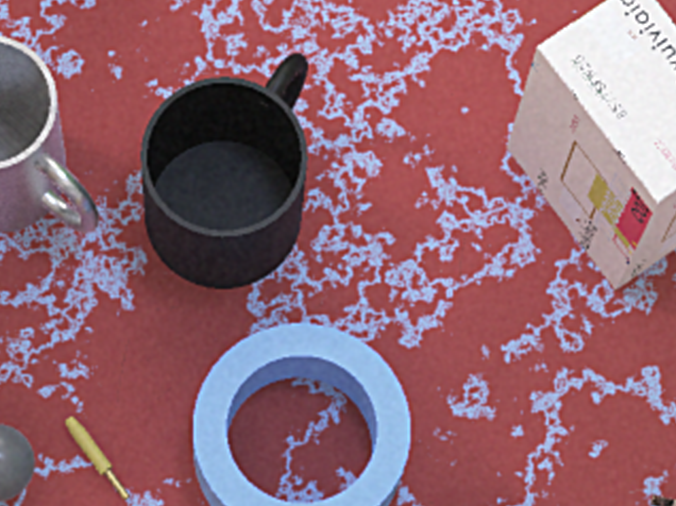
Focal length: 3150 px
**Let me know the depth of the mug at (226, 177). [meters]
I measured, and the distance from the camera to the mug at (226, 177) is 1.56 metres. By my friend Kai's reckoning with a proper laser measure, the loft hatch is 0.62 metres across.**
1.56 metres

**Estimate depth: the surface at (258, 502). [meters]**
around 1.47 metres

